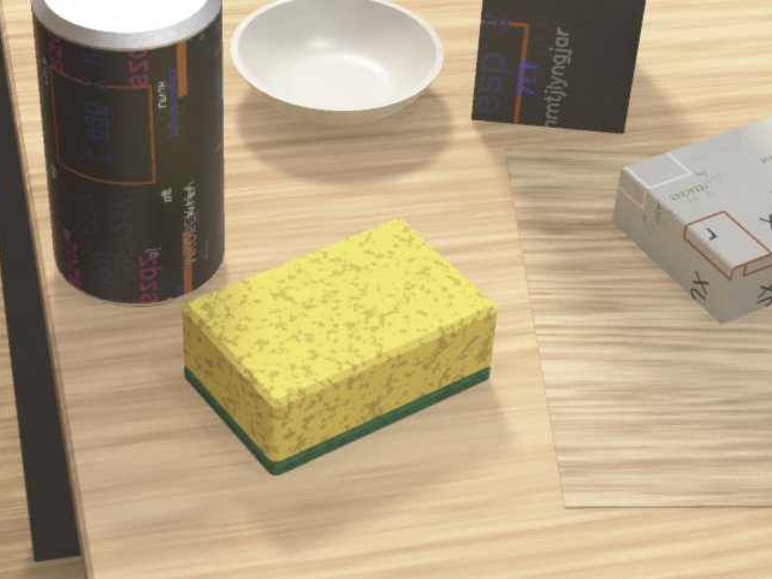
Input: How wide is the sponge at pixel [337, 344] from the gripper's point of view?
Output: Something like 2.7 inches.
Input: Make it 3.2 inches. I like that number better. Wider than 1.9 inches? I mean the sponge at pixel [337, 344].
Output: Yes
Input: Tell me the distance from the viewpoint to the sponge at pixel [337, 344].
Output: Estimated at 25.4 inches.
